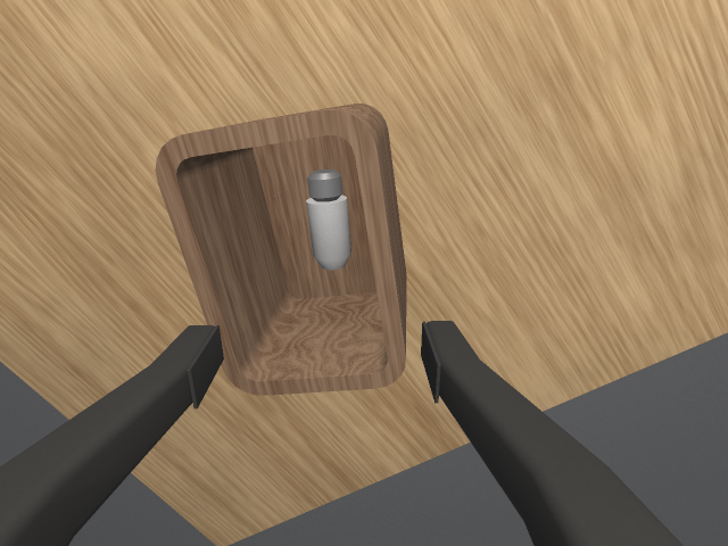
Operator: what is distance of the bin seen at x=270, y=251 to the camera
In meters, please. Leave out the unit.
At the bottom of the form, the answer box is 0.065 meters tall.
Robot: 0.223
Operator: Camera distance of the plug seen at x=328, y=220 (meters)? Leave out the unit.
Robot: 0.203
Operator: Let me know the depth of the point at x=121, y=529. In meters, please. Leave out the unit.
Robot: 1.923
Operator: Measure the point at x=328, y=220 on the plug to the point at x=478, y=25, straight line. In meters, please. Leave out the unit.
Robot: 0.111
